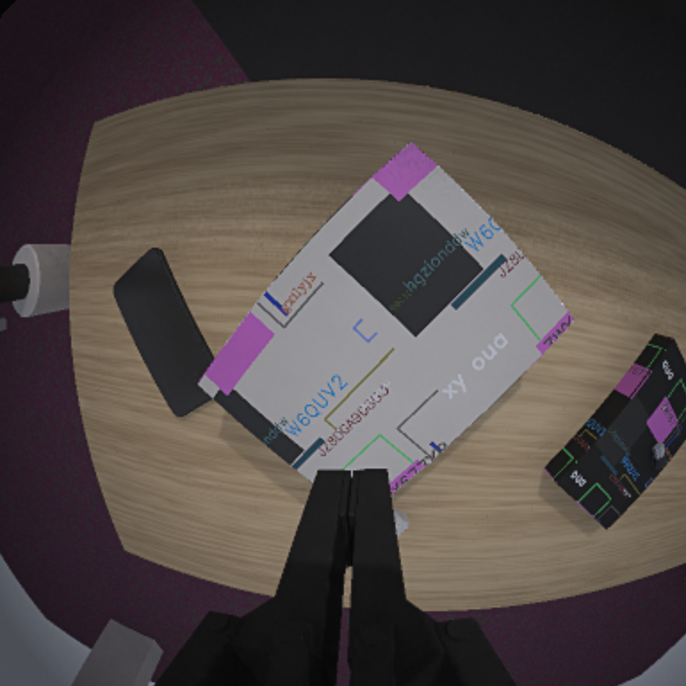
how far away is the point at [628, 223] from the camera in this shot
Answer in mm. Relative to the camera, the point at [628, 223] sits at a depth of 213 mm.
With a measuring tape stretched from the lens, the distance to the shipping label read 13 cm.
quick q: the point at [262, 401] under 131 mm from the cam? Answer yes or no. No.
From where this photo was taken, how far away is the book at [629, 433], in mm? The book at [629, 433] is at a depth of 219 mm.
